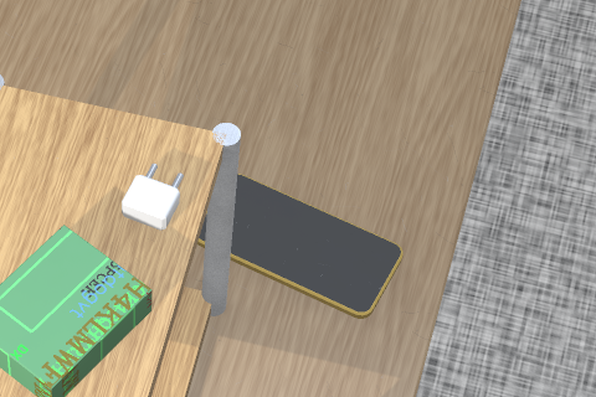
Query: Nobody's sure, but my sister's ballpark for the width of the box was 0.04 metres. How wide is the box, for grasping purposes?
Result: 0.1 metres
